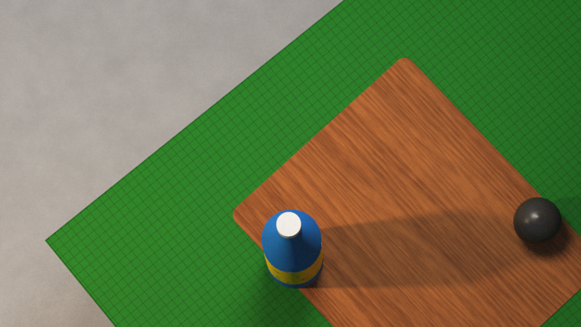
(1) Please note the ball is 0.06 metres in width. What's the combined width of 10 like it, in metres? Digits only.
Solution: 0.6
